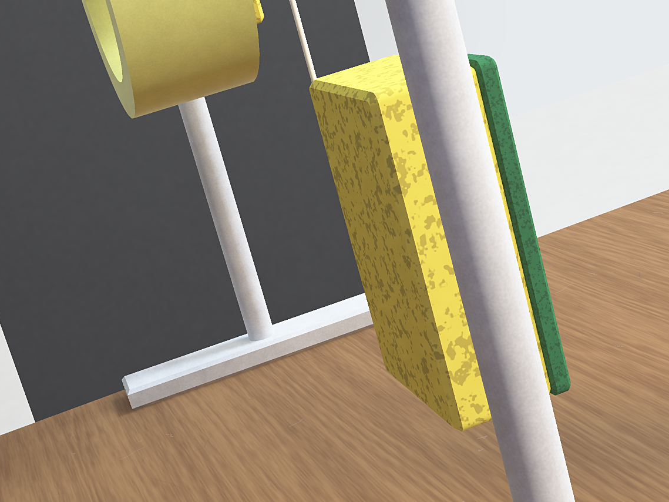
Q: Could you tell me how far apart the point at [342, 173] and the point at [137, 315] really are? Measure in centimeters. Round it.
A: 114
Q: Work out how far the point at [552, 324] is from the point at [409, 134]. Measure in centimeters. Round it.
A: 7
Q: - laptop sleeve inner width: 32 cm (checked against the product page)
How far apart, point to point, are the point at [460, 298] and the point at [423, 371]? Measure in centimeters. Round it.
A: 3
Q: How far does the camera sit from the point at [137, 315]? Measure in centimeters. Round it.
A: 150
